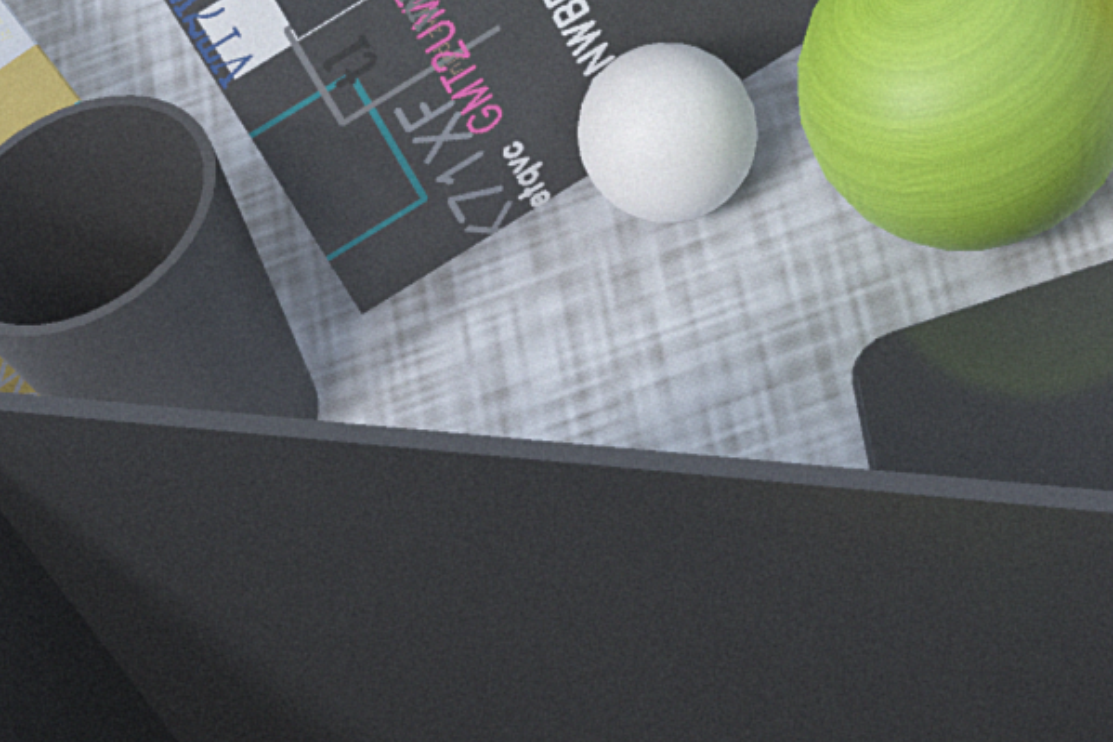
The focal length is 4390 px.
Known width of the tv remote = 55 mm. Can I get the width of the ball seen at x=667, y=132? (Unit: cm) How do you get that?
Distance ≈ 103.7 cm
Edge pixels: (604, 70), (729, 195)
Size in the image = √((729 - 604)² + (195 - 70)²) = 177 px
True size = distance × size in the image / focal length = 103.7 × 177 / 4390 = 4.2 cm
